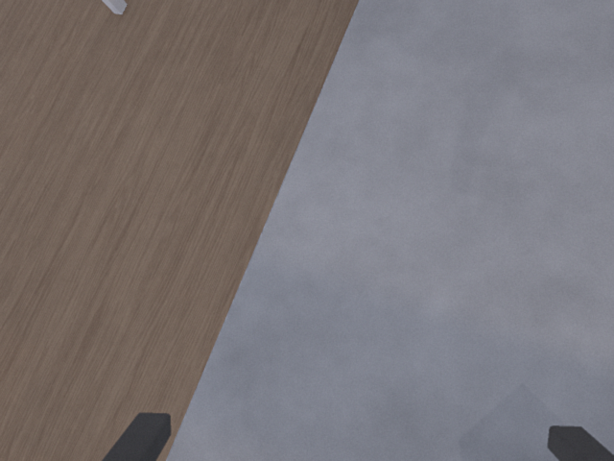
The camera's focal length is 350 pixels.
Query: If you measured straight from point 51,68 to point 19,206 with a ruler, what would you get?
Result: 61.2 cm
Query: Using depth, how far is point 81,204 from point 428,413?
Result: 135.9 cm
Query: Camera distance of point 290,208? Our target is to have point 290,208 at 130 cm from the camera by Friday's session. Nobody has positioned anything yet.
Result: 24.2 cm
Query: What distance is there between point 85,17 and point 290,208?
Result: 180 cm
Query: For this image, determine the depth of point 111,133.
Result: 127.6 cm
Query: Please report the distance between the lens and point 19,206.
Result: 131.6 cm
